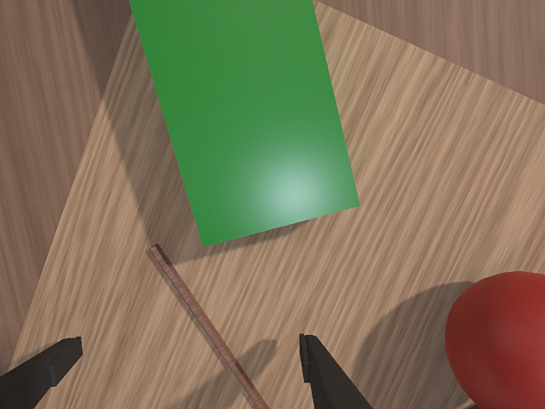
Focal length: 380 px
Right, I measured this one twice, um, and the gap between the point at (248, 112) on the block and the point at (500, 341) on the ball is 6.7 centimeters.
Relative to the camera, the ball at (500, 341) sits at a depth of 7.3 centimeters.
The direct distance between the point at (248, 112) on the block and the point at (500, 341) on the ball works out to 6.7 centimeters.
